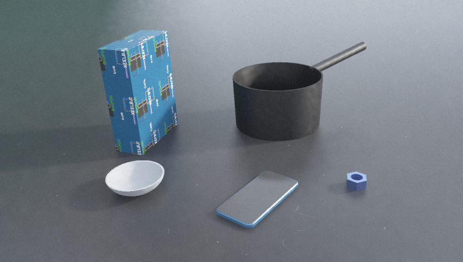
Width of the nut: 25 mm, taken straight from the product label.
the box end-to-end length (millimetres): 188
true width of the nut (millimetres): 25
